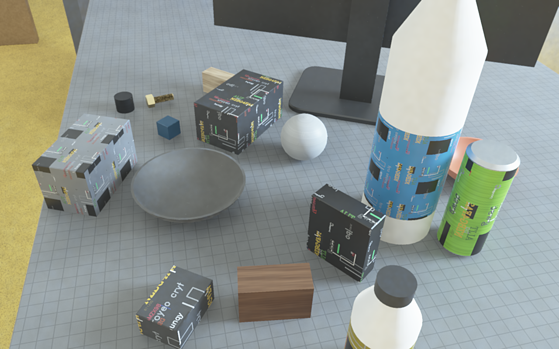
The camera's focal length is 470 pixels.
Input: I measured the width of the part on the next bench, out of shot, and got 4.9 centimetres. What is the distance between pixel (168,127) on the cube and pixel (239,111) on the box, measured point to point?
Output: 11.7 centimetres.
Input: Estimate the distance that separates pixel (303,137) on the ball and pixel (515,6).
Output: 36.6 centimetres.
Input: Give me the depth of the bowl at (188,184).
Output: 62.5 centimetres.
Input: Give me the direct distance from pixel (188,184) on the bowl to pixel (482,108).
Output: 52.9 centimetres.
